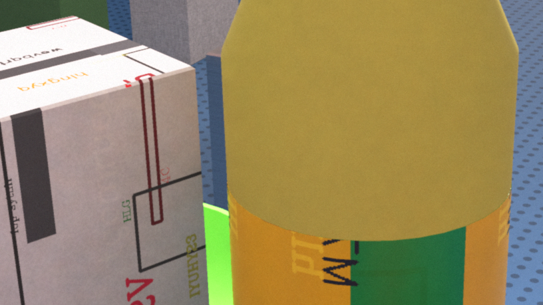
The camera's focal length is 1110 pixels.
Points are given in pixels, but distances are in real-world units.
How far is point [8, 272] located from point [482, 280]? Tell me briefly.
Looks like 11.9 cm.
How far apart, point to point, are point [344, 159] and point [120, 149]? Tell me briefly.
Roughly 6.3 cm.
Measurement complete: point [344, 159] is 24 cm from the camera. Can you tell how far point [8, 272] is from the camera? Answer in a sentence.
It's 25.7 cm away.
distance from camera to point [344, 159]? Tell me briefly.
Using the given value, 24 cm.
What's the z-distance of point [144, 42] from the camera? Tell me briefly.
307 cm from the camera.
